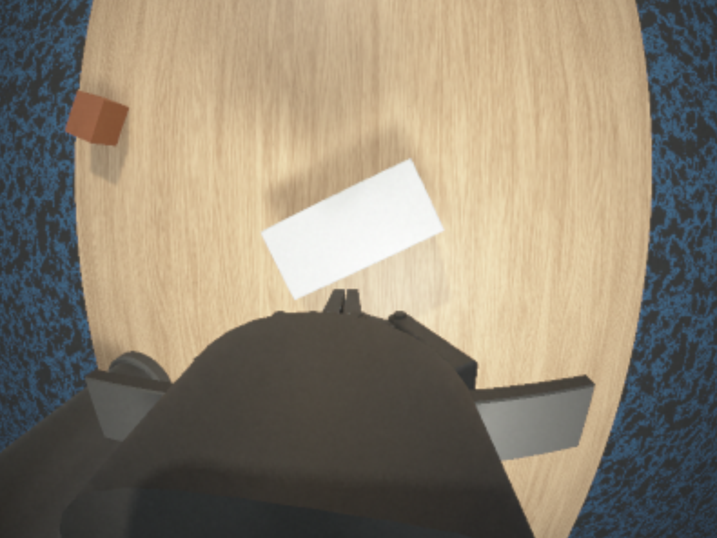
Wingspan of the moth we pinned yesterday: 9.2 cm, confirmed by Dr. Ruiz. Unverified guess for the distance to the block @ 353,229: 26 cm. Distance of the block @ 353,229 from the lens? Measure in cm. 27.4 cm
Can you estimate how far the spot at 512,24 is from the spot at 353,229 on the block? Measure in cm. 25.7 cm
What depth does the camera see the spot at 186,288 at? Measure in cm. 37 cm
